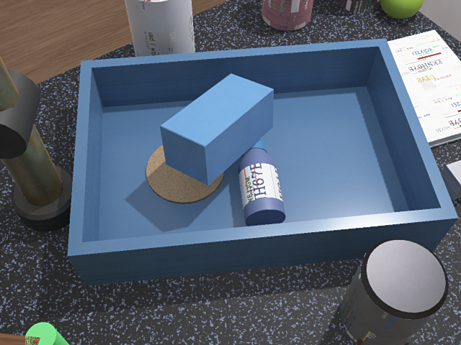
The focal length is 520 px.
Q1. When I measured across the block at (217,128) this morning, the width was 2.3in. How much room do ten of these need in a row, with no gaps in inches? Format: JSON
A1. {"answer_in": 23}

